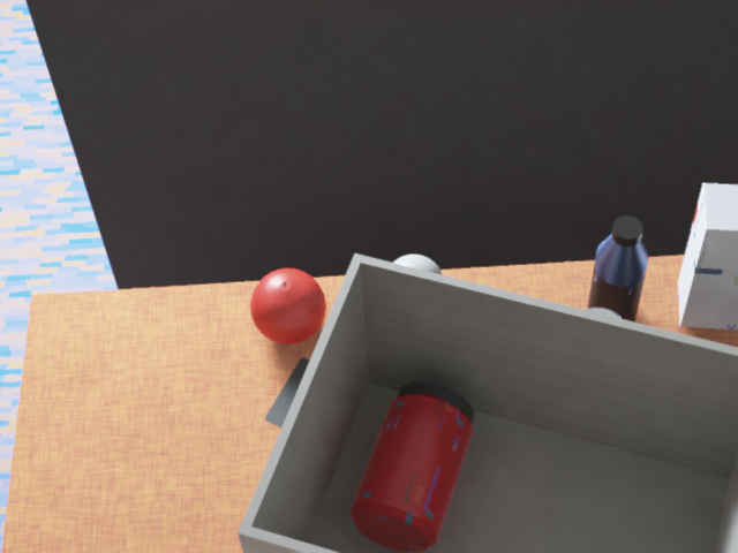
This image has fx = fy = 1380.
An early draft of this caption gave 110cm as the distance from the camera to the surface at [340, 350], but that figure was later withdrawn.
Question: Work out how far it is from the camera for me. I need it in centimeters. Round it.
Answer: 130cm

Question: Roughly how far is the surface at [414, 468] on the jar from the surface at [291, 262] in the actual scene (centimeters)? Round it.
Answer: 85cm

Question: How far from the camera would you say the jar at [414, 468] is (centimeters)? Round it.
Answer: 131cm

